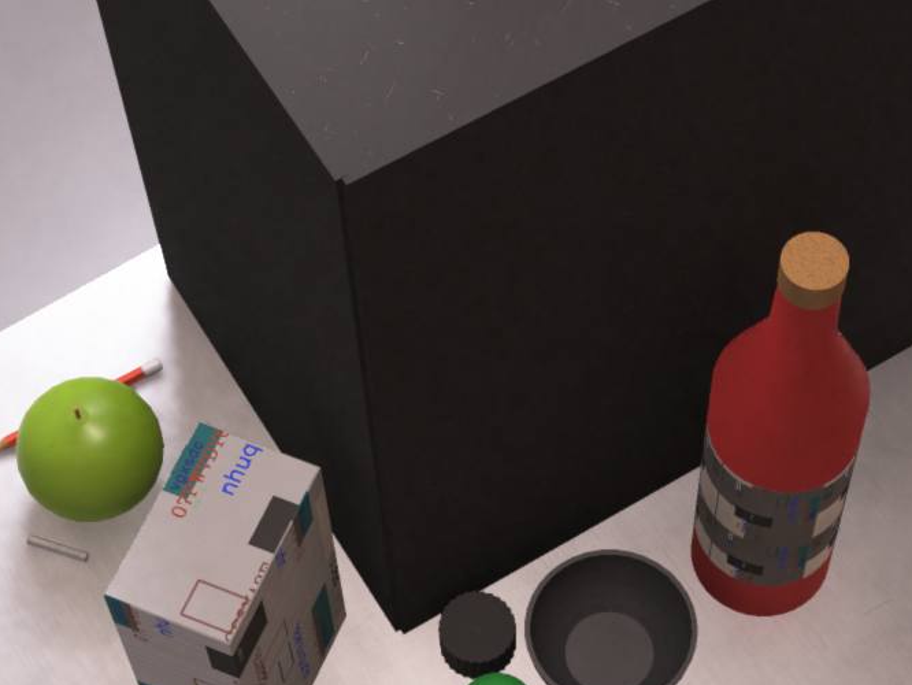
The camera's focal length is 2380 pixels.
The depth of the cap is 125.3 cm.
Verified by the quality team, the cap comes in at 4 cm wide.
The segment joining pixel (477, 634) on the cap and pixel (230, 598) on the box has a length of 19.3 cm.
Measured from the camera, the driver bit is 128.7 cm away.
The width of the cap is 4 cm.
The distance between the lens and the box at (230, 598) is 108.6 cm.
